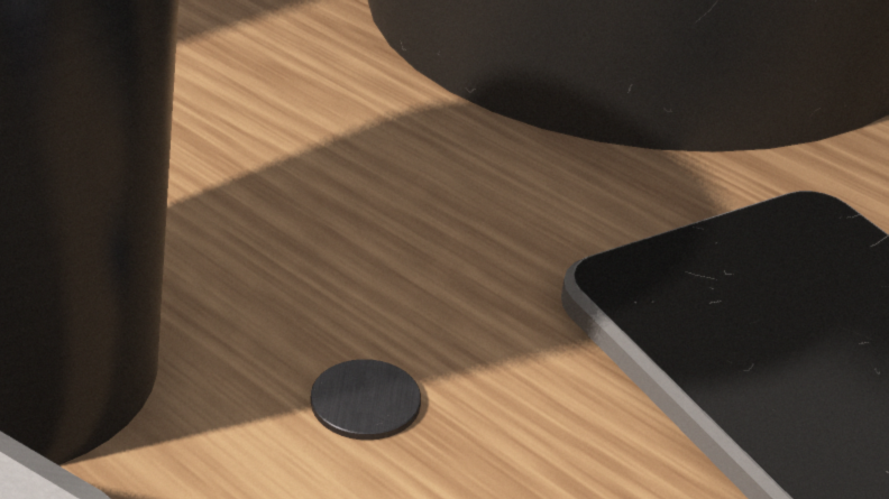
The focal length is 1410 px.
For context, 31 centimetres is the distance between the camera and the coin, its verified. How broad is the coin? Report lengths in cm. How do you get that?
Depth: about 31.0 cm (your figure)
Opposite edges: (311, 399), (420, 399)
Size in the image = 420 - 311 = 109 px
Real size = depth * size in the image / focal length = 31.0 * 109 / 1410 = 2.4 cm
